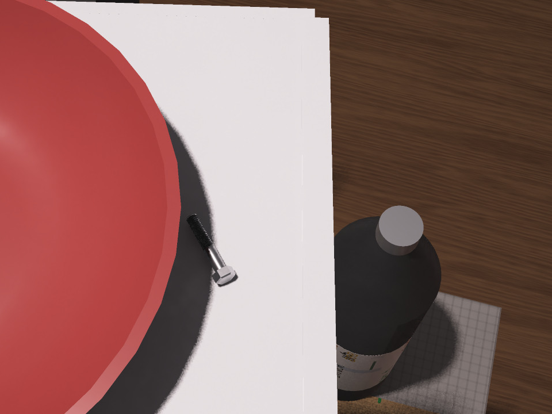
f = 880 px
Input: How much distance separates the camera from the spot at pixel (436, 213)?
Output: 195.7 centimeters.
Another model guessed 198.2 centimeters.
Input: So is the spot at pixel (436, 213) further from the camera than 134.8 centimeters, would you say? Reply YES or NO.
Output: YES.
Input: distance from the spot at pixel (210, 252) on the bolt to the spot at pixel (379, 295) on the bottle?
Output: 42.8 centimeters.
